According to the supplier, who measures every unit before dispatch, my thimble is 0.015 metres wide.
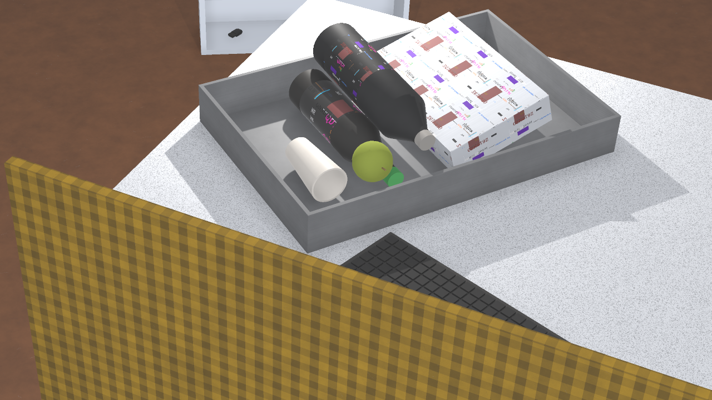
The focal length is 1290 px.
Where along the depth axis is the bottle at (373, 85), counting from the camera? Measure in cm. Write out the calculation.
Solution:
Actual size ~ 8.6 cm
Endpoints: (358, 107), (396, 71)
Size in pixels = sqrt((396 - 358)**2 + (107 - 71)**2) = 52 px
Depth = focal length * actual size / size in pixels = 1290 * 8.6 / 52 = 213.3 cm
